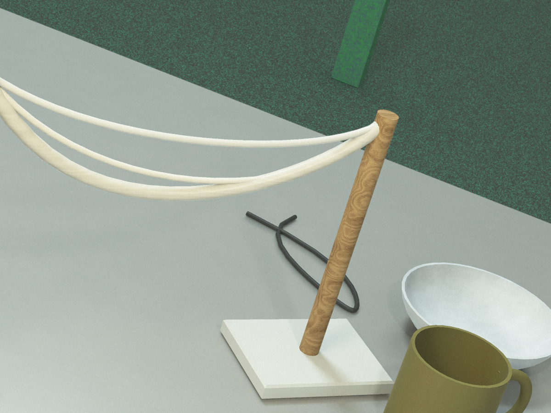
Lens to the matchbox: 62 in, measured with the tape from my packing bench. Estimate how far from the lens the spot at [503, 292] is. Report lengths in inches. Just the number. 52.5
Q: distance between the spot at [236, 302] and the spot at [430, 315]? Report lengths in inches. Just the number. 8
